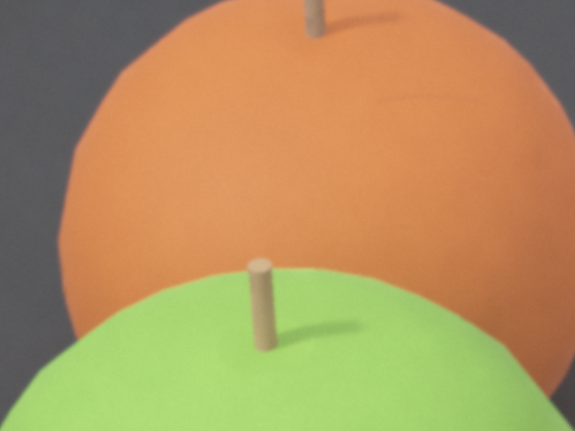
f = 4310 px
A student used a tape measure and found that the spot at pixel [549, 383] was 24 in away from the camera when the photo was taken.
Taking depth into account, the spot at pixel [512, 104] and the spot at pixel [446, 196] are 0.8 in apart.
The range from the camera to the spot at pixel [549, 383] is 24 in.
